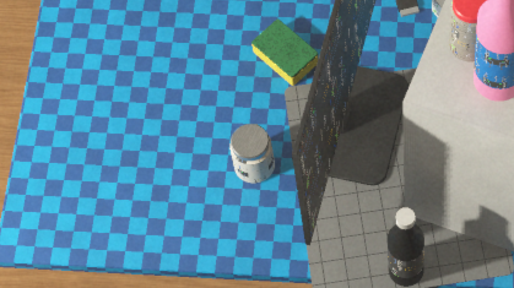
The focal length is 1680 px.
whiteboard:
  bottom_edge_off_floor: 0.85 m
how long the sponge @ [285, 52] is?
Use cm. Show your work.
Depth ~ 302.0 cm
Opposite edges: (262, 32), (307, 71)
Apparent span = sqrt((307 - 262)**2 + (71 - 32)**2) = 60 px
Real span = depth * apparent span / focal length = 302.0 * 60 / 1680 = 10.8 cm
